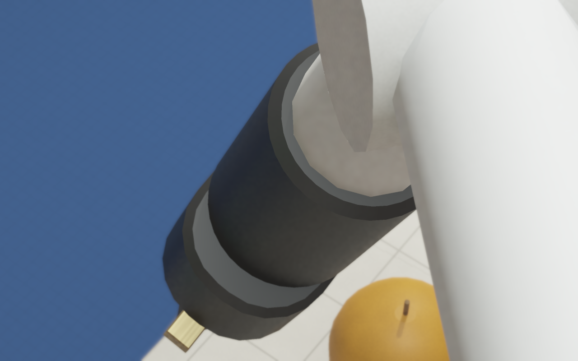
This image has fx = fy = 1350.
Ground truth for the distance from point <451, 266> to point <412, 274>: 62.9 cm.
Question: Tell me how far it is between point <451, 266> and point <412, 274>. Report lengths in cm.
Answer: 62.9 cm.

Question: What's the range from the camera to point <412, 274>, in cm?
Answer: 91.4 cm.

